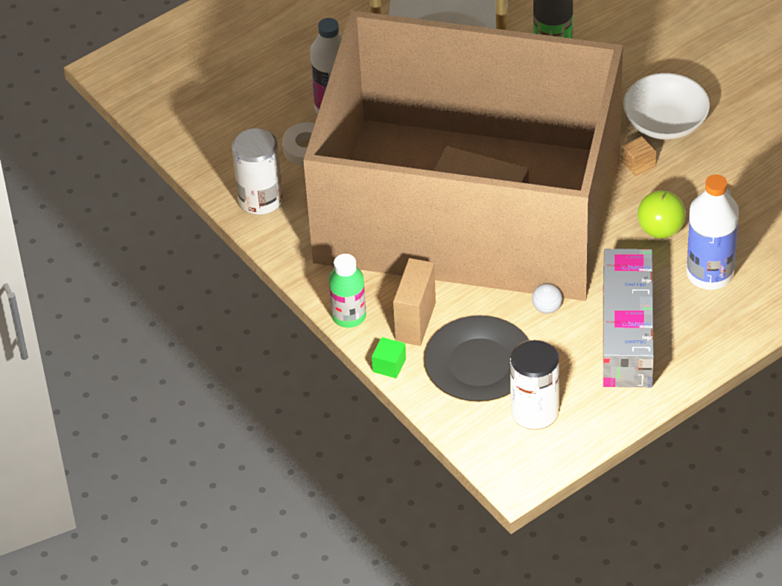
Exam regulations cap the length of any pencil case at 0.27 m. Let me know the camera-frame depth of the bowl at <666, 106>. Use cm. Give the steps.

Actual span ~ 12.7 cm
Opposite edges: (623, 106), (708, 106)
Span in the image = 708 - 623 = 85 px
Focal length ~ 2940 px
Distance = focal length * actual span / span in the image = 2940 * 12.7 / 85 = 439.3 cm
